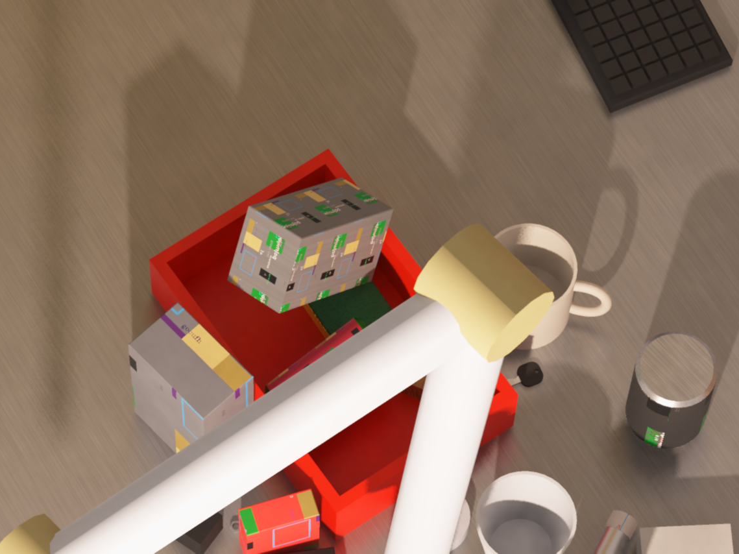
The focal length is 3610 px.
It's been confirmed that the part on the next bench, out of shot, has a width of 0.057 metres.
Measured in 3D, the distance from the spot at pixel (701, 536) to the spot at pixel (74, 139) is 0.7 metres.
